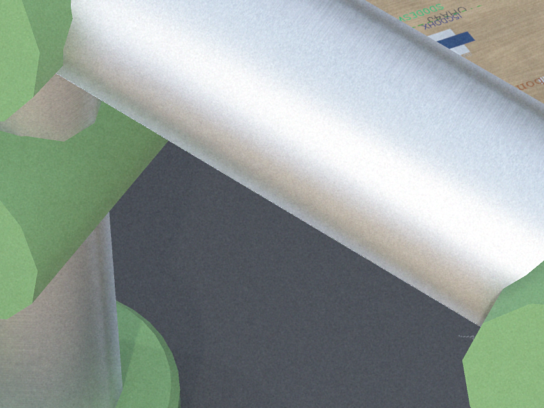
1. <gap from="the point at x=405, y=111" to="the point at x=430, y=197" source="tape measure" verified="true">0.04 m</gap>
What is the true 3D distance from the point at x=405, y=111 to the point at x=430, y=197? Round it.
0.04 m
